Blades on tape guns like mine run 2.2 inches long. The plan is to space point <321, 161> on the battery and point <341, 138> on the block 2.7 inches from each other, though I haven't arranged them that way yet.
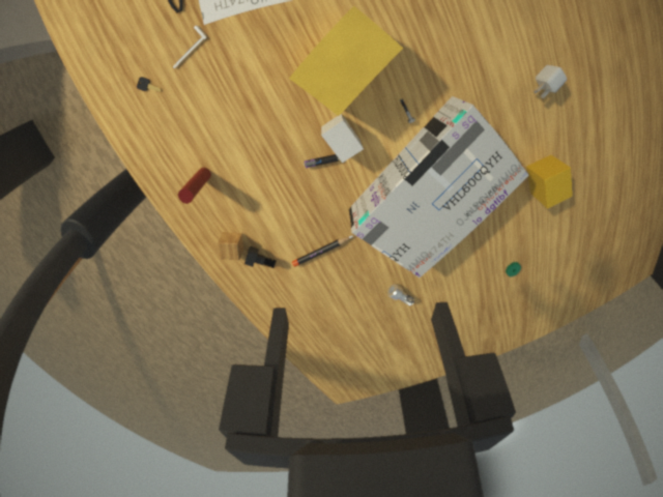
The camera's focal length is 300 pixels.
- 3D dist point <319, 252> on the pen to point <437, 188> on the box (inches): 7.9
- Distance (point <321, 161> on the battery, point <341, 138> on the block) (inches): 2.2
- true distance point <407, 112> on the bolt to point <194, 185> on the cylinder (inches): 10.9
